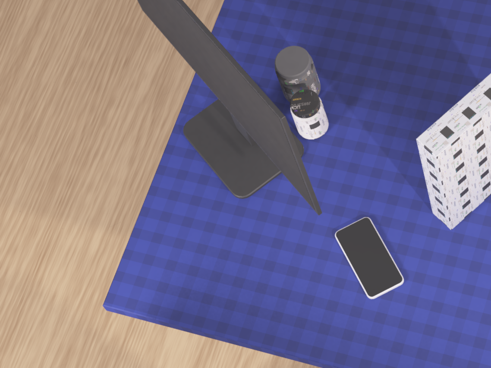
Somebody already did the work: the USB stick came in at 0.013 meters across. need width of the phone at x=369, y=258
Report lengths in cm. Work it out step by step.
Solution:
Depth: about 277.4 cm
Opposite edges: (351, 267), (386, 248)
Size in the image = sqrt((386 - 351)^2 + (267 - 248)^2) = 40 px
Focal length: about 1470 px
Physical size = depth * size in the image / focal length = 277.4 * 40 / 1470 = 7.5 cm
